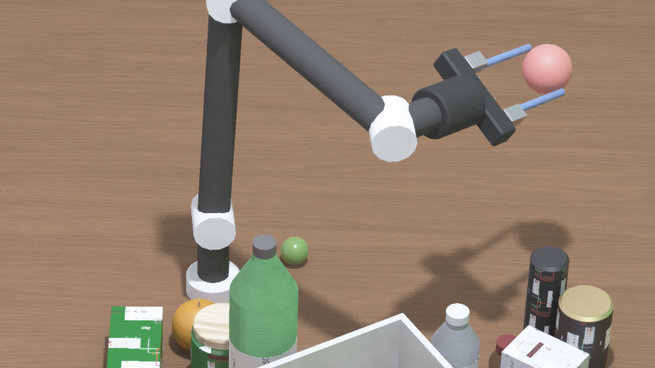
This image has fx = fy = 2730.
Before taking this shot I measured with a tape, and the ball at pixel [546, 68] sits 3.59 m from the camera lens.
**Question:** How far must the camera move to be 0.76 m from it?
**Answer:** 2.83 m.

